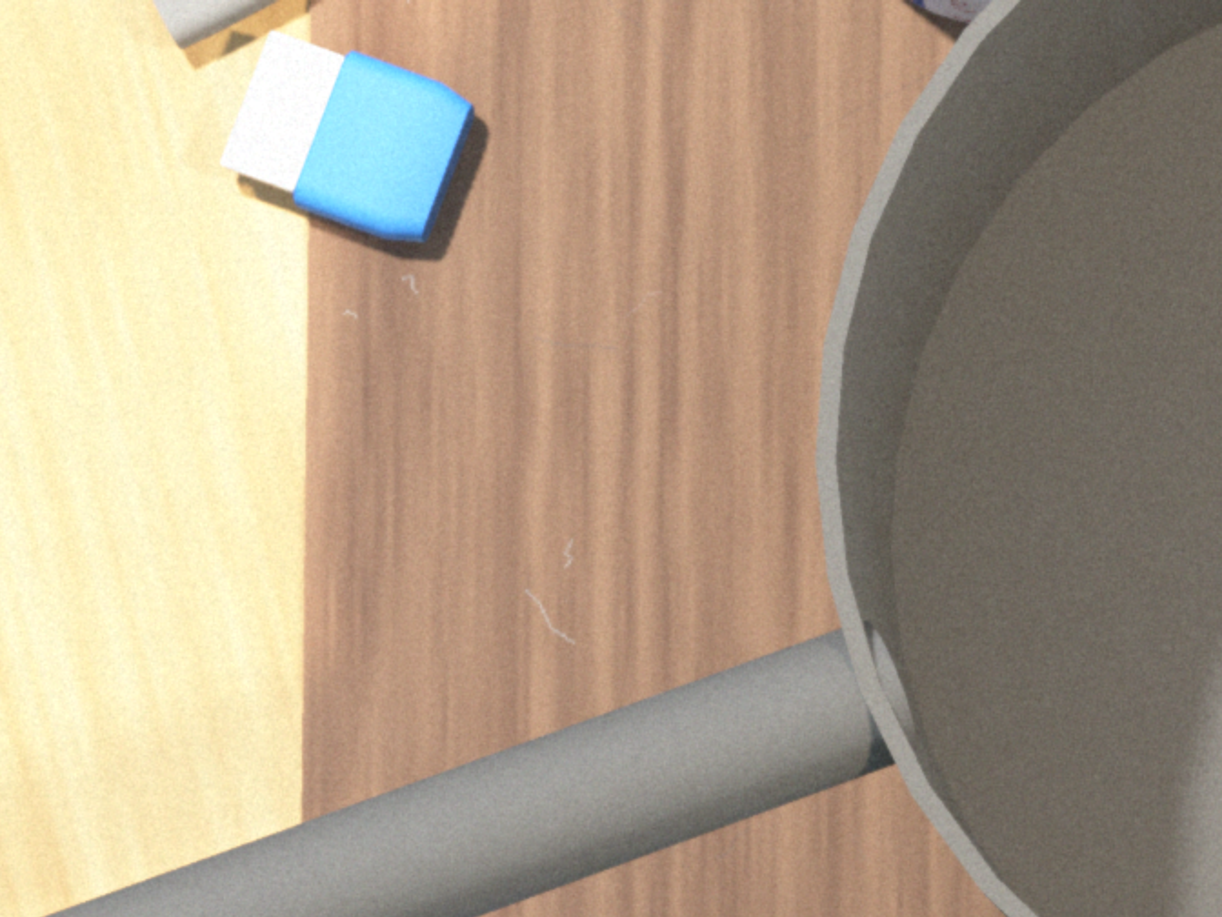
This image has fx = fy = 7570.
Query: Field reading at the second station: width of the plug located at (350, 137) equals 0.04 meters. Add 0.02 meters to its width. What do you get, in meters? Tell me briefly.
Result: That comes to 0.06 meters.
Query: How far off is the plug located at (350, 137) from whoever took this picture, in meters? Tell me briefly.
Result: The camera is 1.37 meters from the plug located at (350, 137).
